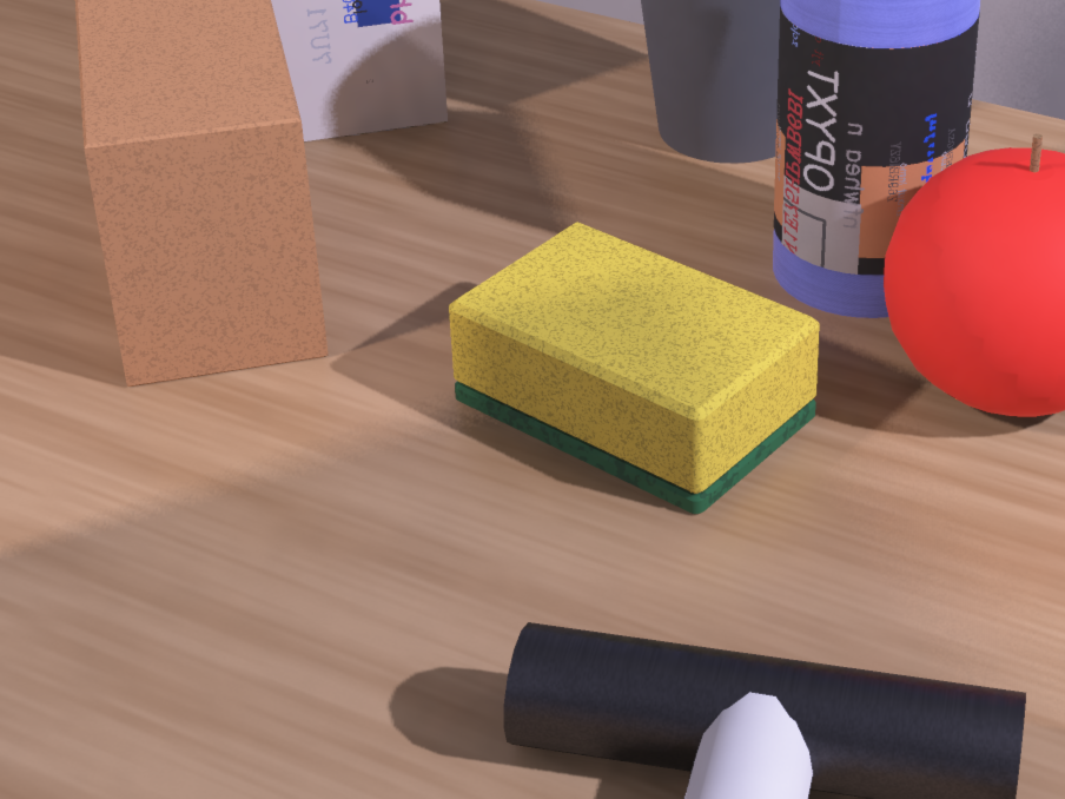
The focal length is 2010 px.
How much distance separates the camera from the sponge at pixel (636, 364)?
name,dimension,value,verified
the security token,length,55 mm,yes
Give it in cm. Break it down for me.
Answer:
Physical size ≈ 9.7 cm
Opposite edges: (460, 296), (795, 432)
Size in the image = √((795 − 460)² + (432 − 296)²) = 362 px
Depth = focal length × physical size / size in the image = 2010 × 9.7 / 362 = 53.9 cm
